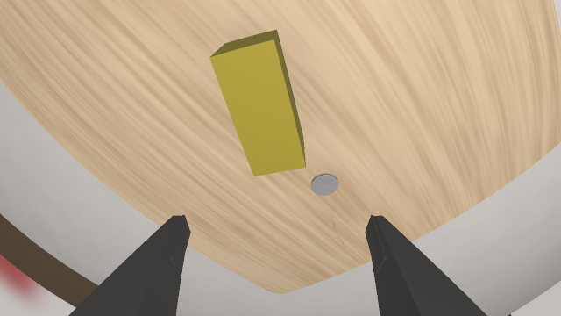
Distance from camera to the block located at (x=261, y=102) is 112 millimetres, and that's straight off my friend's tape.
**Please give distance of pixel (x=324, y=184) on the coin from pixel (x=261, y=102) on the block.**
Roughly 83 millimetres

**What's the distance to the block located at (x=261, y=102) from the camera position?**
112 millimetres

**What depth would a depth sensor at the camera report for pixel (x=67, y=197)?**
Roughly 202 millimetres

